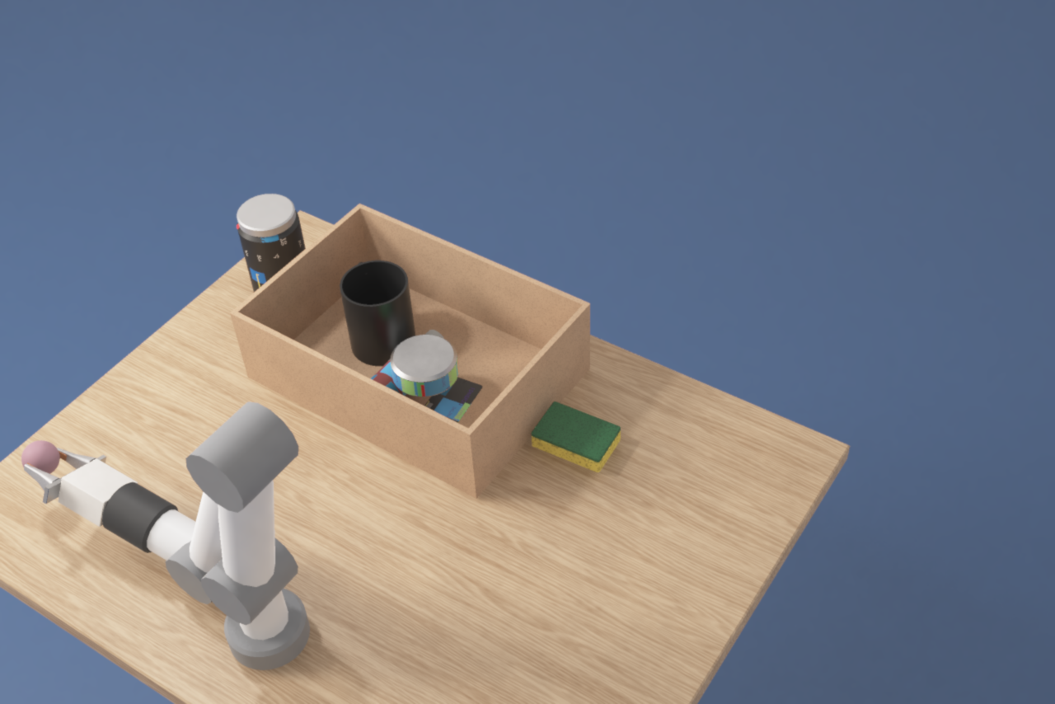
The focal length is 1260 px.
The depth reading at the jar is 1.7 metres.
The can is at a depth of 1.59 metres.
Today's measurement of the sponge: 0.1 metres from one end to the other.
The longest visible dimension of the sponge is 0.1 metres.
